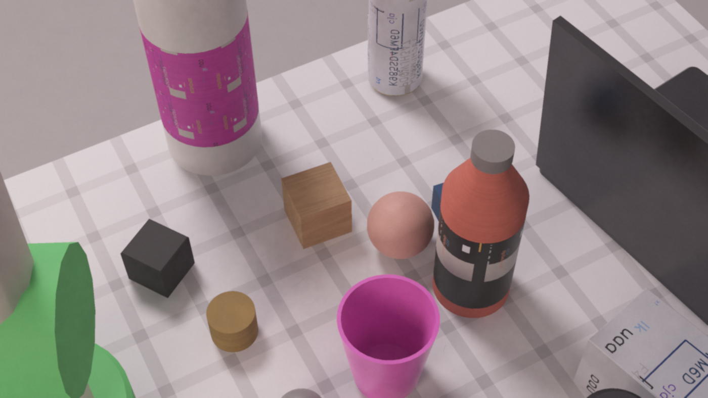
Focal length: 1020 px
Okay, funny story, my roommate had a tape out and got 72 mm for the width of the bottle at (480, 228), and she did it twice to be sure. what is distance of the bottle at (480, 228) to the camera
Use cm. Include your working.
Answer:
Actual size = 7.2 cm (as stated)
Endpoints: (439, 215), (522, 231)
Size in the image = √((522 − 439)² + (231 − 215)²) = 85 px
Distance = focal length × actual size / size in the image = 1020 × 7.2 / 85 = 86.4 cm
